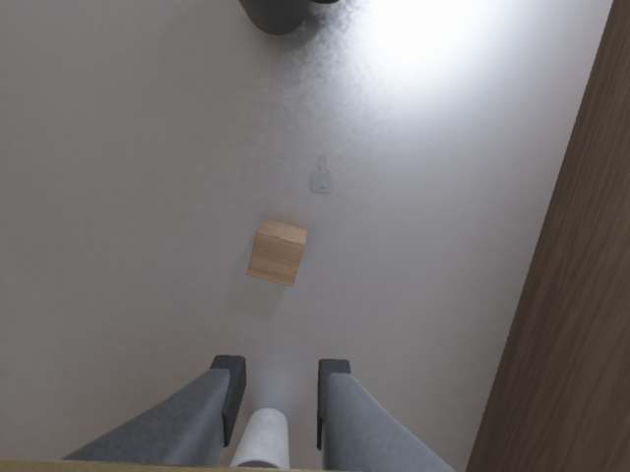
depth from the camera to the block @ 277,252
40 cm
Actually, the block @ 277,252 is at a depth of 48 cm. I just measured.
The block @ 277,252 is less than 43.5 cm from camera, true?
No
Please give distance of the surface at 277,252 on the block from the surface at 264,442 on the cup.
33.5 cm
